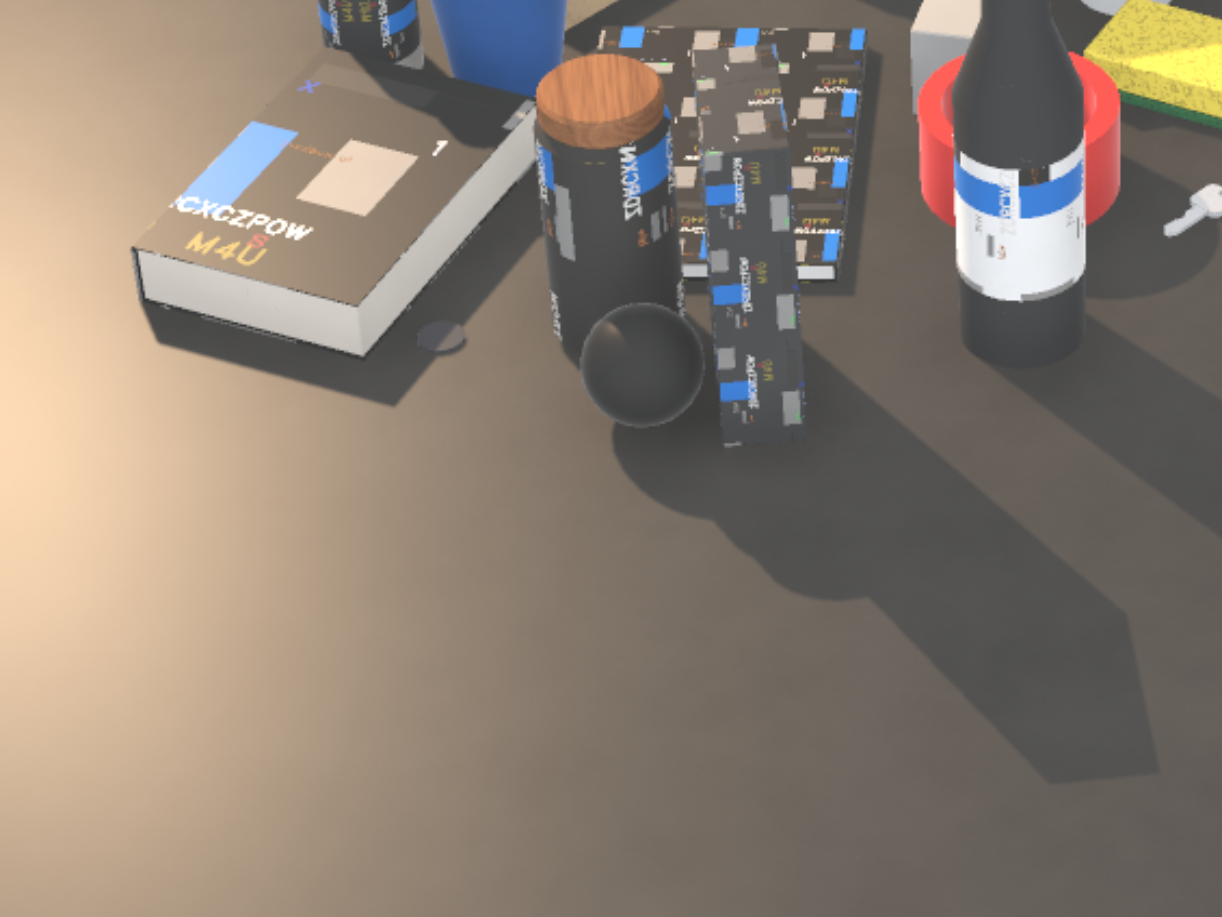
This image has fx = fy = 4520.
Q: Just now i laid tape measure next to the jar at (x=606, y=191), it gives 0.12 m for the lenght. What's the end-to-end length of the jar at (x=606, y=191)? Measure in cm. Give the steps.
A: True size ≈ 12.0 cm (given)
There's nothing to calculate: the length is 12.0 cm.
